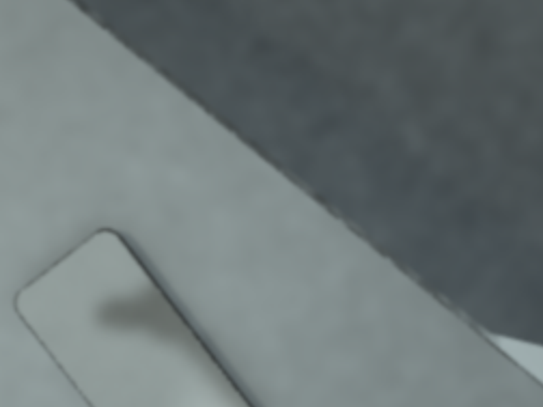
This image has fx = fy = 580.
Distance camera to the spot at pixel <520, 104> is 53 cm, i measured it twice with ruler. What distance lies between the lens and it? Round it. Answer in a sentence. That's given as 53 cm.
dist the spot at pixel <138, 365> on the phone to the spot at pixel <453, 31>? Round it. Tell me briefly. 37 cm
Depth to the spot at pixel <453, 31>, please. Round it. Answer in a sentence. The depth is 51 cm.
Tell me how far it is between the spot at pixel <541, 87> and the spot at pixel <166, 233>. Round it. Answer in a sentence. I get 33 cm.
